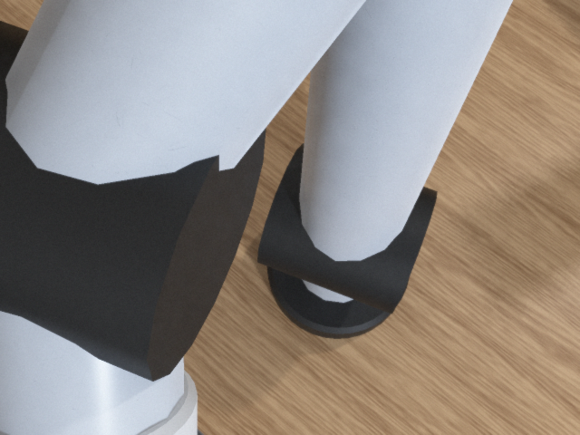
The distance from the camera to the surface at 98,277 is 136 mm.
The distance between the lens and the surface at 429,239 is 454 mm.
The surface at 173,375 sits 177 mm from the camera.
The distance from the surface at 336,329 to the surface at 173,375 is 241 mm.
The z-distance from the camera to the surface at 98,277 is 136 mm.
